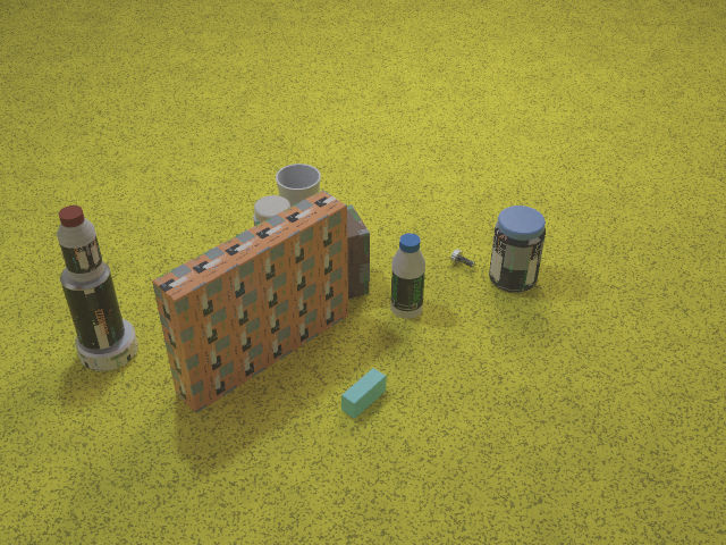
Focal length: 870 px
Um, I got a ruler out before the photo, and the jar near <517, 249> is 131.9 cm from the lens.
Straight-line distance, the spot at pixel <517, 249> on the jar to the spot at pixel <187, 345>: 51.8 cm.
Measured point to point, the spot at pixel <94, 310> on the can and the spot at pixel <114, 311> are 3.3 cm apart.
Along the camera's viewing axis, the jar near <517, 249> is 131.9 cm out.
